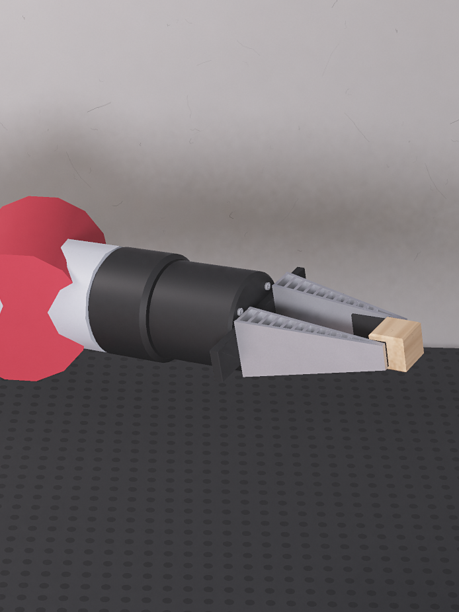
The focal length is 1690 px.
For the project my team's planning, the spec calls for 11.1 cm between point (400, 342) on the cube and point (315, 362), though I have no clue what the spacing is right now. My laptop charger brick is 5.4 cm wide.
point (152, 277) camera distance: 105.1 cm.
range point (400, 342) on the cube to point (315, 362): 5.5 cm.
